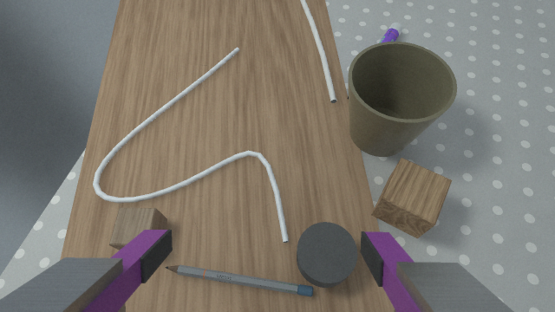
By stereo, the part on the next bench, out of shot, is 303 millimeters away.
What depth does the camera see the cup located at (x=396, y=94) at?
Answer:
319 millimeters.
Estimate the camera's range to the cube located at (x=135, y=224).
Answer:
259 millimeters.
